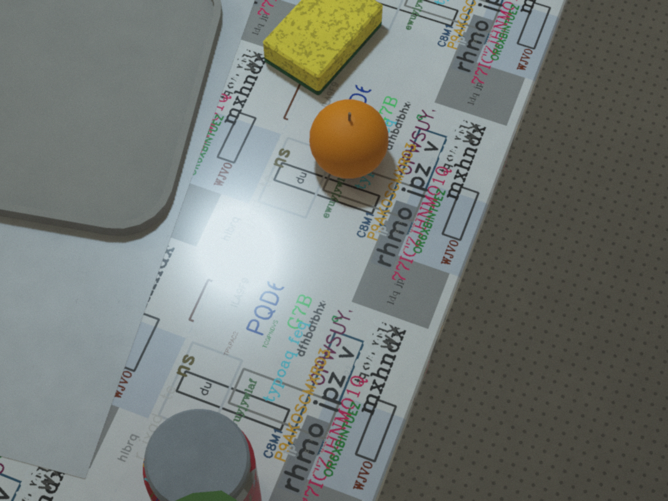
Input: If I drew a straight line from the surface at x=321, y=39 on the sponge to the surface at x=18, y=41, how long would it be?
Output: 27.5 cm.
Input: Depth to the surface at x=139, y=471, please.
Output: 105.2 cm.
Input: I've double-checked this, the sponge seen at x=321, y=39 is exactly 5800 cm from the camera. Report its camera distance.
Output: Roughly 119.1 cm. The 5800 cm figure must have the wrong number or unit.
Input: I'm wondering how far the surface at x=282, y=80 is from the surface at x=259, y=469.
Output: 35.7 cm.
